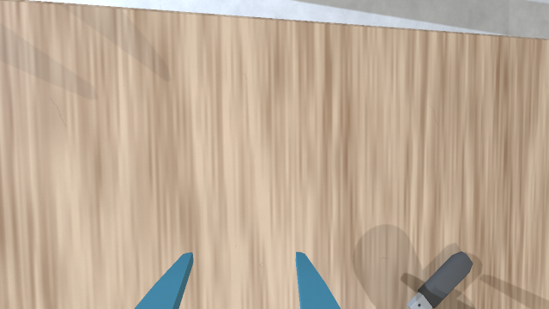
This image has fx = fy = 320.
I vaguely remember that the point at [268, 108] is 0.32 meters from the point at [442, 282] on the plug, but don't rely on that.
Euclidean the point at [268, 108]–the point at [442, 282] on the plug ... 0.158 meters.
